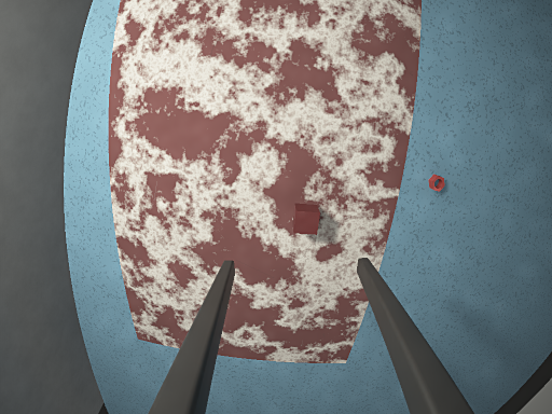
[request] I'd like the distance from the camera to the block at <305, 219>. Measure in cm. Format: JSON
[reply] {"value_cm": 26.4}
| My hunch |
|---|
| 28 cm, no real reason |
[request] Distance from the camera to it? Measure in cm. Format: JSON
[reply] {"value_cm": 26.4}
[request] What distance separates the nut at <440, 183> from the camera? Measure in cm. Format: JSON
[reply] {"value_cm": 26.9}
